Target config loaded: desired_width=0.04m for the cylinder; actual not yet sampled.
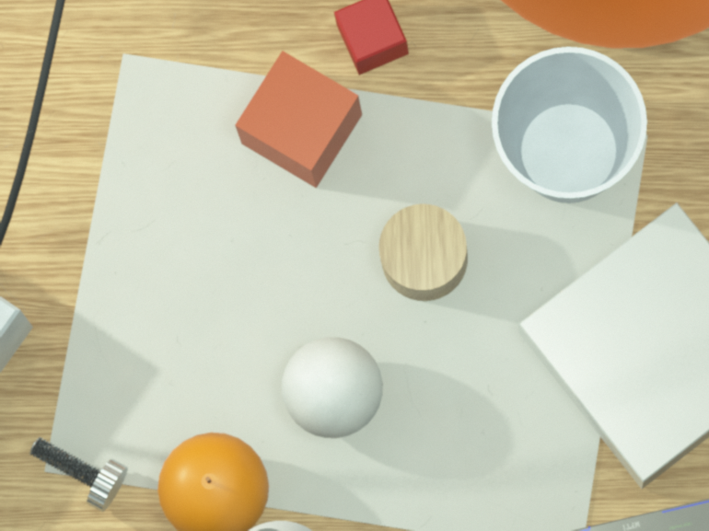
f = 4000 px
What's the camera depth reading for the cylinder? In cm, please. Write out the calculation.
Physical size ~ 4.9 cm
Opposite edges: (379, 252), (467, 252)
Apparent size = 467 - 379 = 88 px
Distance from the camera = focal length * physical size / apparent size = 4000 * 4.9 / 88 = 222.7 cm
